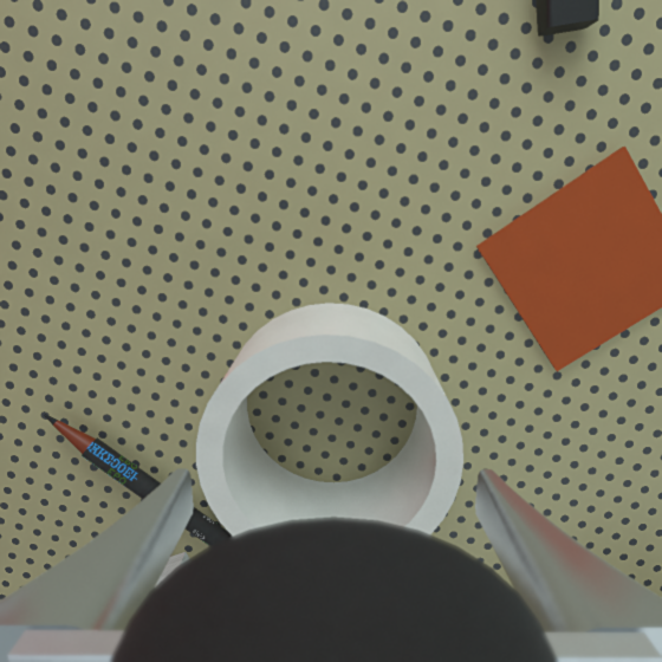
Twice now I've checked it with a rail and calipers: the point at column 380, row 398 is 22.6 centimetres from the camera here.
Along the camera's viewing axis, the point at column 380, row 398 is 22.6 centimetres out.
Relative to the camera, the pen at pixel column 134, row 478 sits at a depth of 22.9 centimetres.
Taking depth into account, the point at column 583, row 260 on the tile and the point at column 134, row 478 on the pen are 21.4 centimetres apart.
